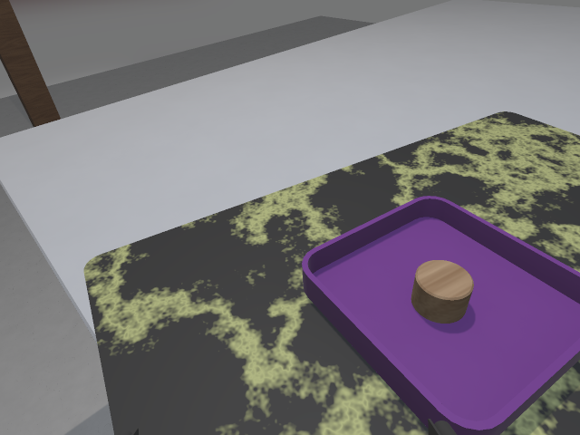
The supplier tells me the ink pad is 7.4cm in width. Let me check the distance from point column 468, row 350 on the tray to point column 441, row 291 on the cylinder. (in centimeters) 4cm.
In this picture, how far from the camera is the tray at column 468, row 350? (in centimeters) 24.7cm.
